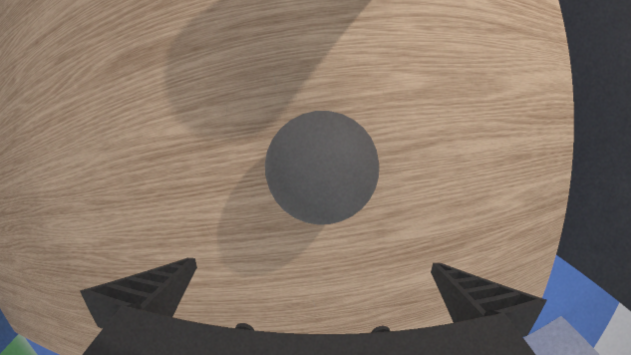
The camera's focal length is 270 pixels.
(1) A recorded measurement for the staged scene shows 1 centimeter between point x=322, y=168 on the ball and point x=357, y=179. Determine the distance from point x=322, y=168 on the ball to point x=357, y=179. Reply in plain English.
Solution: It's 1 centimeter, as stated.
